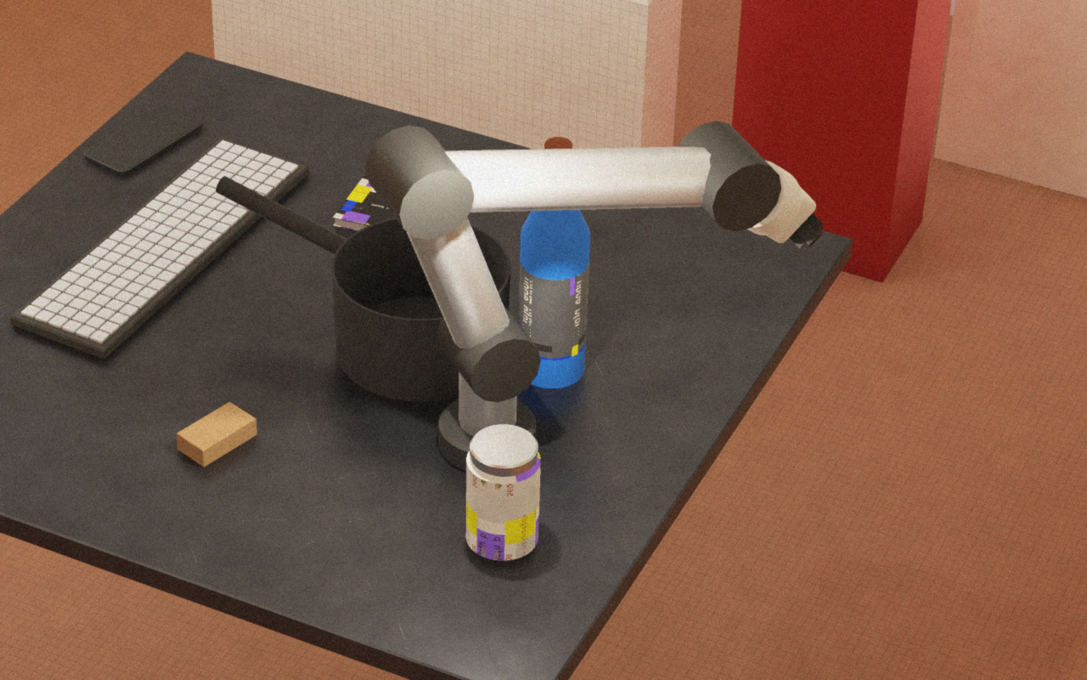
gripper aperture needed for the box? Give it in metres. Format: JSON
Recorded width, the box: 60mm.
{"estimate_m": 0.06}
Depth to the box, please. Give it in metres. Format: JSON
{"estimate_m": 3.59}
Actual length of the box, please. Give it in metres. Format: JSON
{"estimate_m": 0.1}
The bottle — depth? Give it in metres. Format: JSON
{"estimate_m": 3.62}
